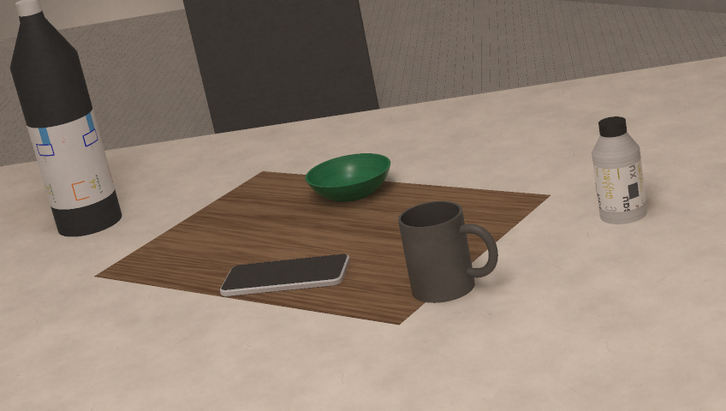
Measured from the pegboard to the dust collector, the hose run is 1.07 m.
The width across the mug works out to 0.1 m.
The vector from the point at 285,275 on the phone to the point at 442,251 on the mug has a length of 0.22 m.
